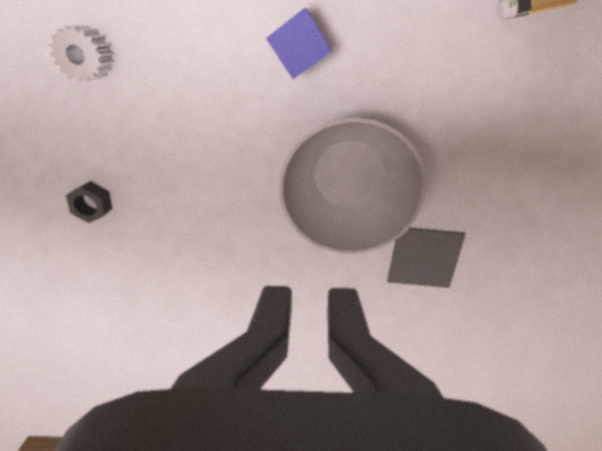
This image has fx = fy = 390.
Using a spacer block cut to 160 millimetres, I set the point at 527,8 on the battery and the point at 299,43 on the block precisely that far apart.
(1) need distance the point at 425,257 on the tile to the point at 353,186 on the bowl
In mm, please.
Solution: 105
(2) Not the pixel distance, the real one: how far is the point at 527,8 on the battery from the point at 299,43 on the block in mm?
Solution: 160
